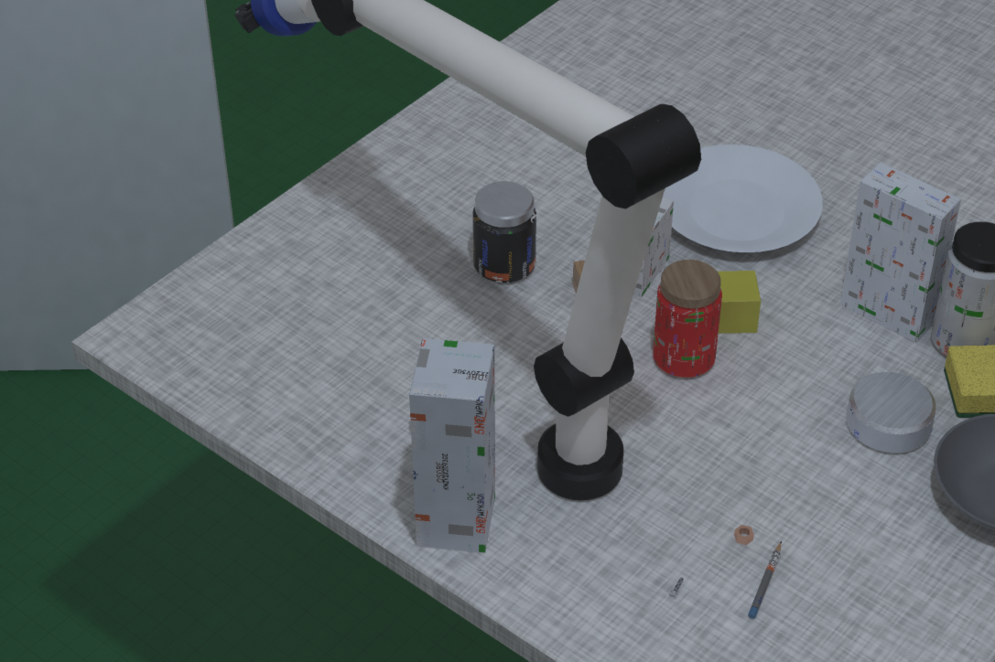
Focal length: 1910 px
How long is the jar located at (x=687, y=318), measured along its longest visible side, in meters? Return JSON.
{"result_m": 0.12}
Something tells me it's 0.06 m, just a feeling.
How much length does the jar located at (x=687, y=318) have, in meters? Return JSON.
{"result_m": 0.12}
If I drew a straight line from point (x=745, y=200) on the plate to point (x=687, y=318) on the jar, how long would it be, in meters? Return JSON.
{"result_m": 0.31}
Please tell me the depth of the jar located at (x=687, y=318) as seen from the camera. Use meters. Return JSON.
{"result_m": 1.88}
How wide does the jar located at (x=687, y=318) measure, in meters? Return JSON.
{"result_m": 0.06}
